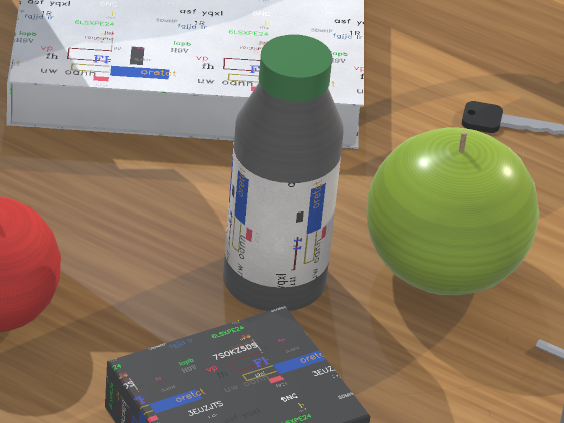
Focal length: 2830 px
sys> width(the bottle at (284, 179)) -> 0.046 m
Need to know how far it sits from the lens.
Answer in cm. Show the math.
Actual size ≈ 4.6 cm, as given
Edges: (233, 167), (337, 178)
Size in pixels = √((337 - 233)² + (178 - 167)²) = 105 px
Distance = focal length × actual size / size in pixels = 2830 × 4.6 / 105 = 124.0 cm
